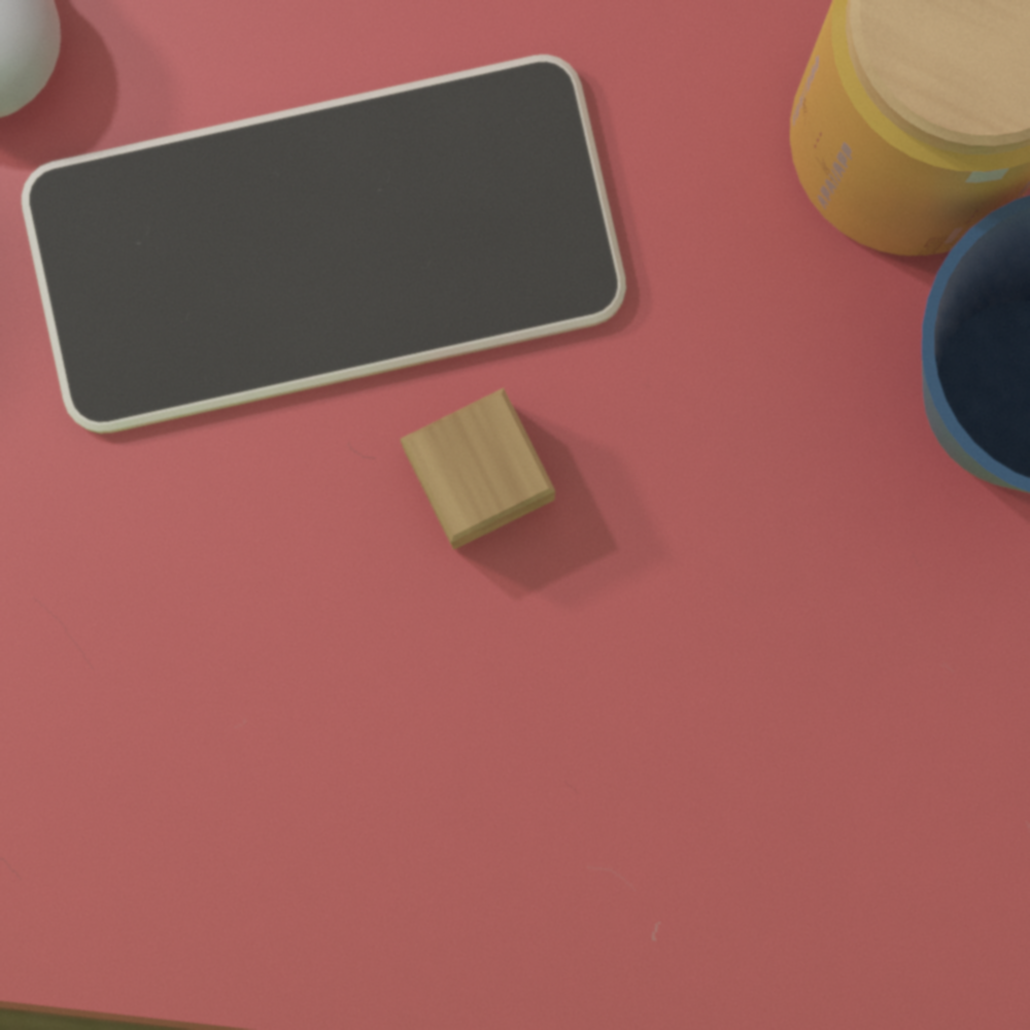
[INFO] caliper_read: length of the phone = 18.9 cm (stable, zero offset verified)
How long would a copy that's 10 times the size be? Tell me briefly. That would be 189 cm.
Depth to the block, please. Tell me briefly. The depth is 111.6 cm.
